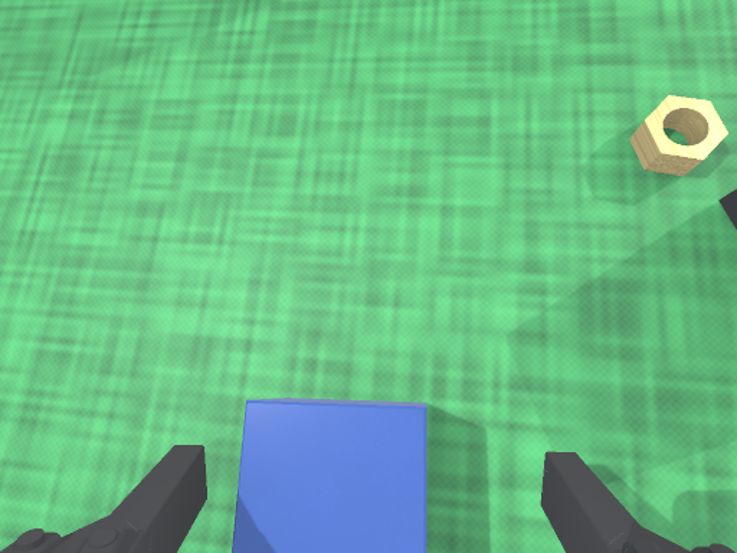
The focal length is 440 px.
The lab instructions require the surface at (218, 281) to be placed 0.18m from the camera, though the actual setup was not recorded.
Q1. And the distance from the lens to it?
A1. 0.191m

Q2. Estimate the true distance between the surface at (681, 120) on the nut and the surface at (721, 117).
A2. 0.021m

